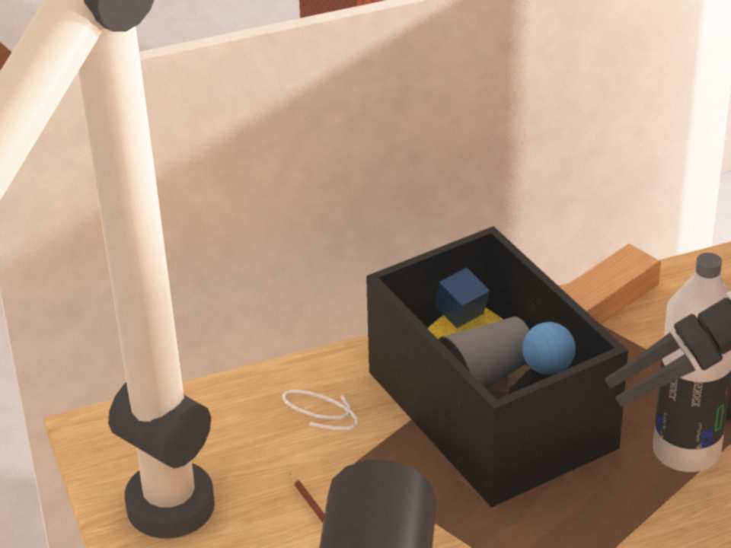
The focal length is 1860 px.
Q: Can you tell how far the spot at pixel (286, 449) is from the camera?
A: ~2.43 meters
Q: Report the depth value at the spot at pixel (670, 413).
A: ~2.33 meters
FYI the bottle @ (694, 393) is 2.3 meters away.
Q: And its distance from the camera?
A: 2.3 meters
